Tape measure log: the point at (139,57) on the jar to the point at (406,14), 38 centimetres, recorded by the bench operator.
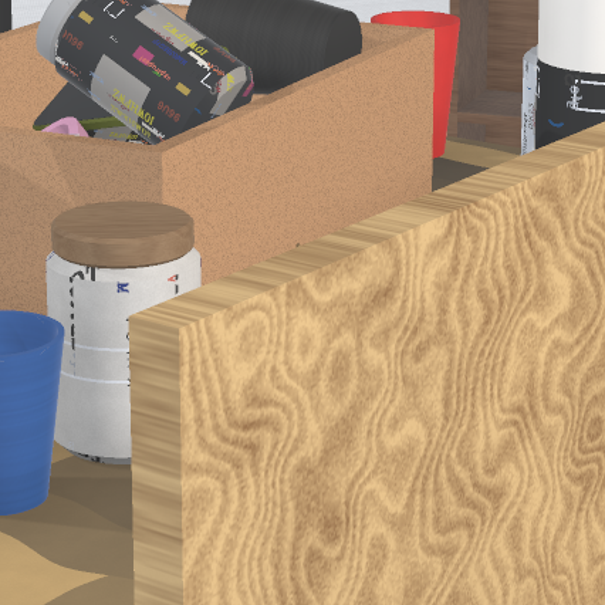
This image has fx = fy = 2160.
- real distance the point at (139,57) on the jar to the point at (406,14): 38 centimetres
